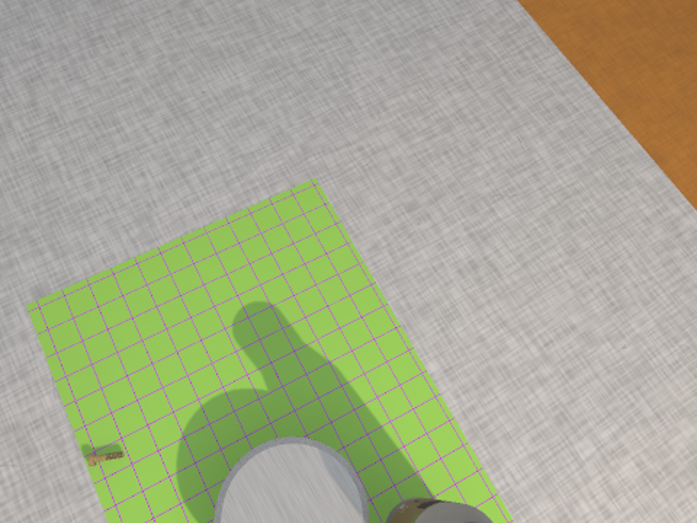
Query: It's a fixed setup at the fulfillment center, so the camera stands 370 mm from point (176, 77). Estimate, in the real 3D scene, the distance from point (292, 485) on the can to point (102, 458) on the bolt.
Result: 97 mm
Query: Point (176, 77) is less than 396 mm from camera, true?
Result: yes
